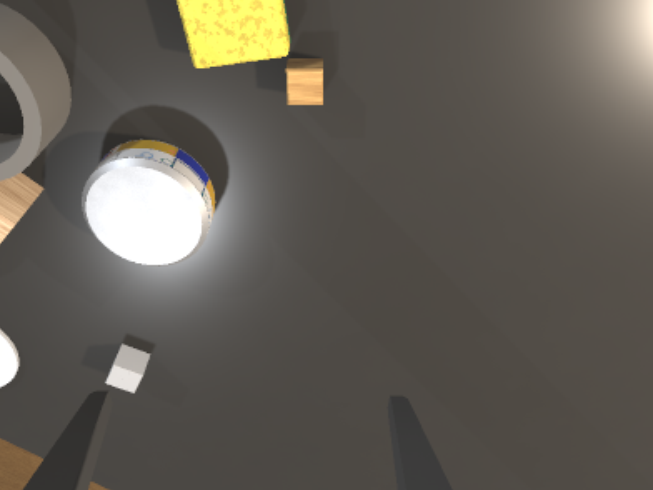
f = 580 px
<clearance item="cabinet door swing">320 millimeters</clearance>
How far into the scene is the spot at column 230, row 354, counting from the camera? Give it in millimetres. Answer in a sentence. I'd say 502 millimeters.
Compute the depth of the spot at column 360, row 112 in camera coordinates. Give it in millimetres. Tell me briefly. About 377 millimeters.
